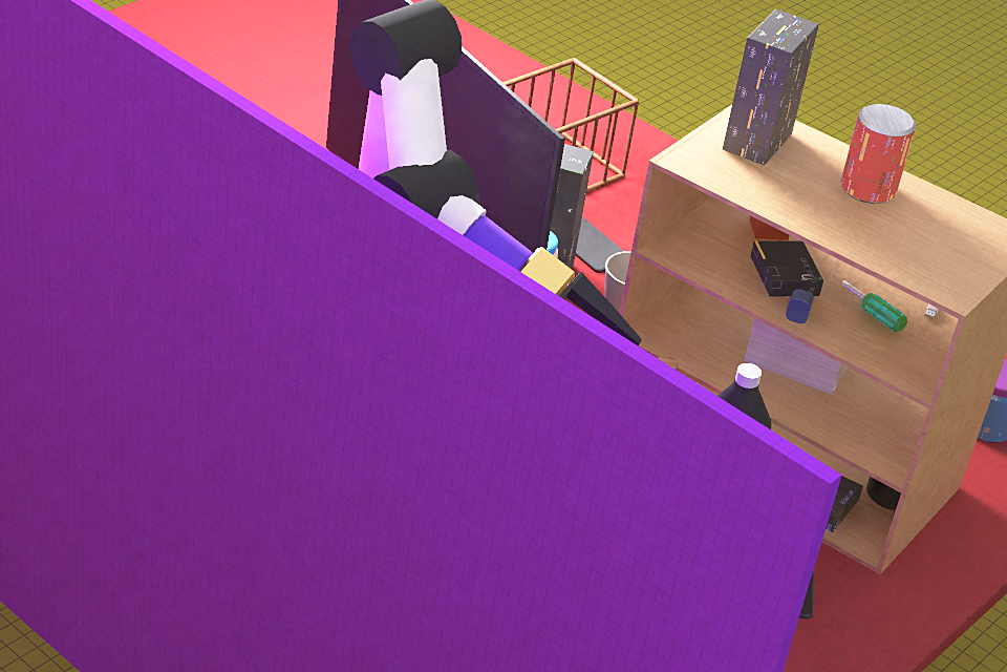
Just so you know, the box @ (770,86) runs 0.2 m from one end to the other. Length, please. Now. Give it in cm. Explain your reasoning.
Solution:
Real size ≈ 20.0 cm (your figure)
Answer: 20.0 cm
